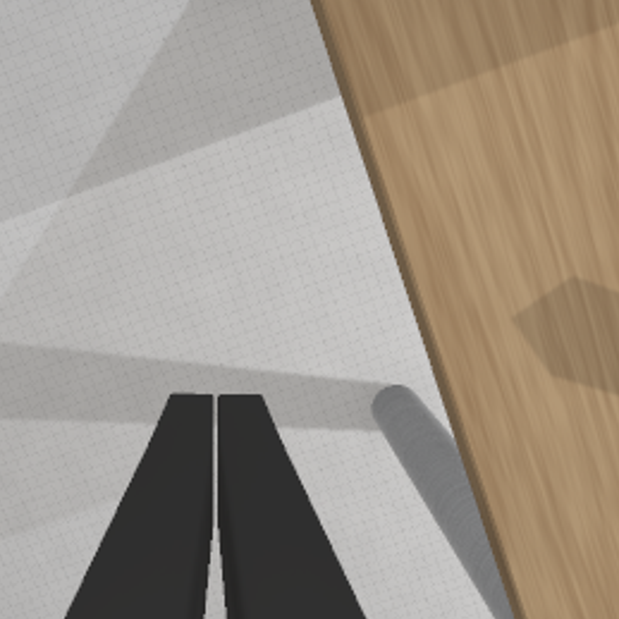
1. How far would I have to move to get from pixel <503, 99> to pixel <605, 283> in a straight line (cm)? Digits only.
13.5
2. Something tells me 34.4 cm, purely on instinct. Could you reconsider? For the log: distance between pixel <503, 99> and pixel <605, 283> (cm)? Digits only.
13.5
